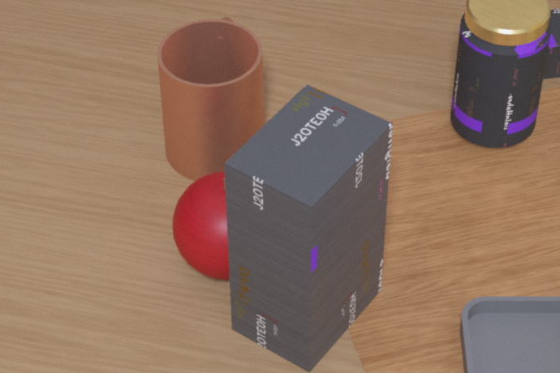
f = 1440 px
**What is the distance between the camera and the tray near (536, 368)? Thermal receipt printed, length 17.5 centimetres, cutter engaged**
98.9 centimetres

